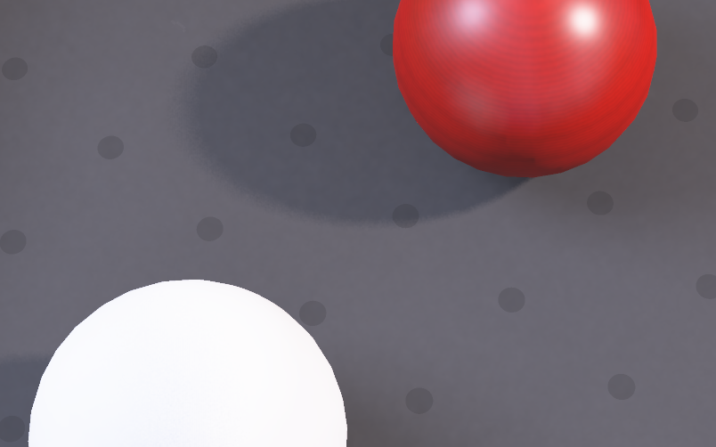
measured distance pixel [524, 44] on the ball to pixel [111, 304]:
73 millimeters
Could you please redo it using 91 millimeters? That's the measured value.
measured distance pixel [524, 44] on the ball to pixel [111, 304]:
91 millimeters
